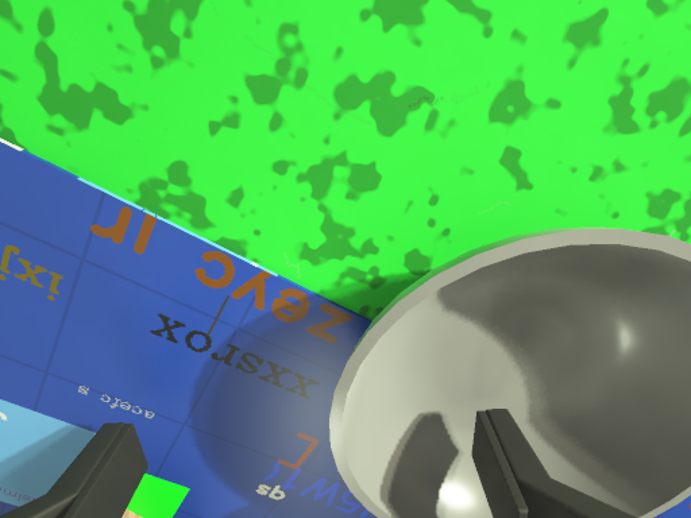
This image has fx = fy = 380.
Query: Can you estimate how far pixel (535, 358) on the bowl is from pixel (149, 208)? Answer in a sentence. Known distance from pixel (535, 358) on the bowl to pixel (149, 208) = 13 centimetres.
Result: From pixel (535, 358) on the bowl to pixel (149, 208) it is 13 centimetres.
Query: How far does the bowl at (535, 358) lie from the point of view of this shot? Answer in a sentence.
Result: The bowl at (535, 358) is at a depth of 12.8 centimetres.
